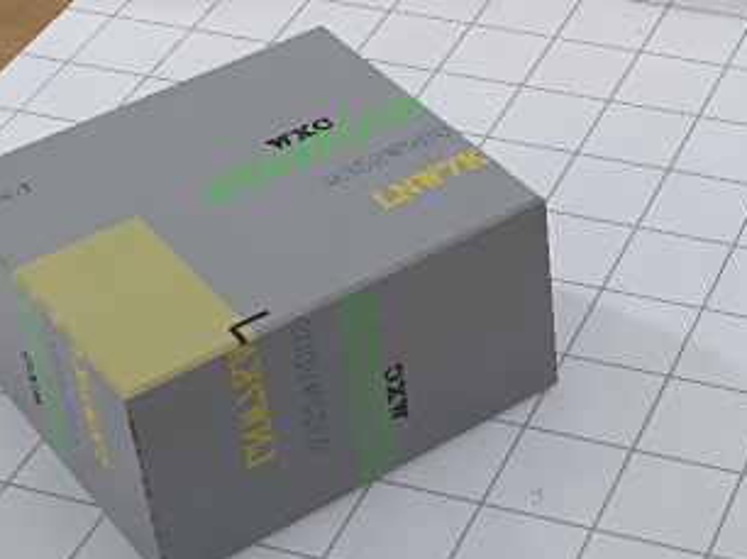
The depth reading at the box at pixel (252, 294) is 0.343 meters.
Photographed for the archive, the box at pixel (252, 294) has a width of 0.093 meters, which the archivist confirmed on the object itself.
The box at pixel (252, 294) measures 0.093 meters across.
